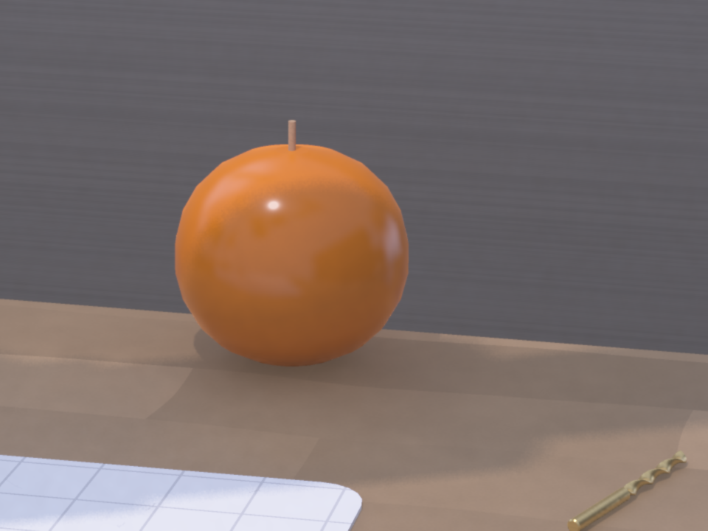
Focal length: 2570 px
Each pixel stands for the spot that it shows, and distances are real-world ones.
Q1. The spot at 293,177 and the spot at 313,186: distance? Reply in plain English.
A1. Somewhere around 0.8 cm.

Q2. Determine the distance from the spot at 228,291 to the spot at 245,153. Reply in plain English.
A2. Somewhere around 5.4 cm.

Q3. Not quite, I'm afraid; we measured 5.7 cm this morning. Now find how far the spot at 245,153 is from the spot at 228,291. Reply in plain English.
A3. 5.7 cm

